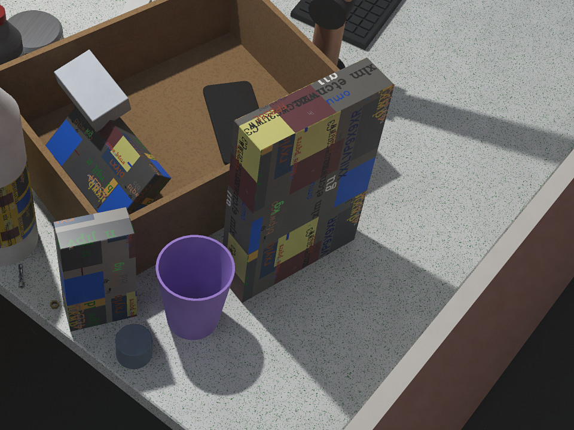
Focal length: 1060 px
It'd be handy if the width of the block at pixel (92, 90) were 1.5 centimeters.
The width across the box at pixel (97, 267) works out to 8.5 centimeters.
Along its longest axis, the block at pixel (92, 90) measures 9.4 centimeters.
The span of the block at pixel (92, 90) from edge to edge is 5.7 centimeters.
